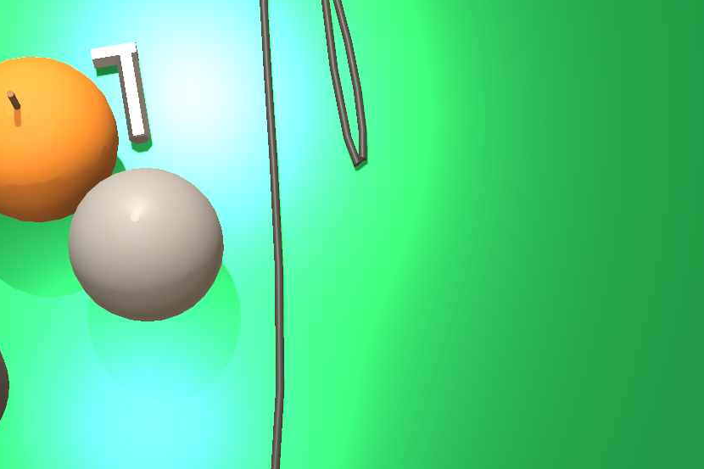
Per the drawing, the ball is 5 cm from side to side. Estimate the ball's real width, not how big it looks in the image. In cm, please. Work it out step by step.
True span ≈ 5.0 cm (given)
Answer: 5.0 cm
